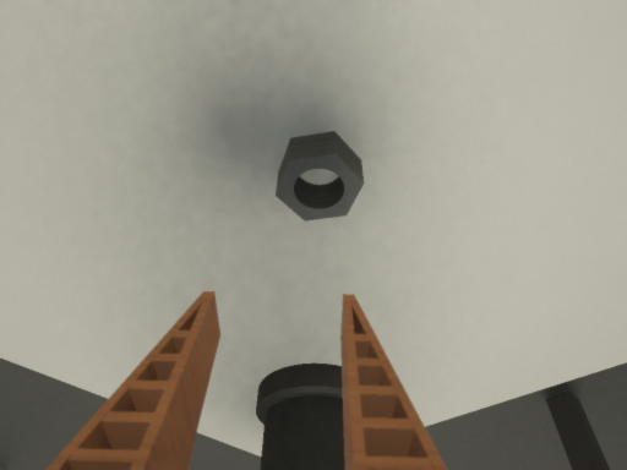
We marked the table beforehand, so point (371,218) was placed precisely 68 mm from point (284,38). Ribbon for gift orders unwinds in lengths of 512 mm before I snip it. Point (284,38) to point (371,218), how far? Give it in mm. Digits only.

68

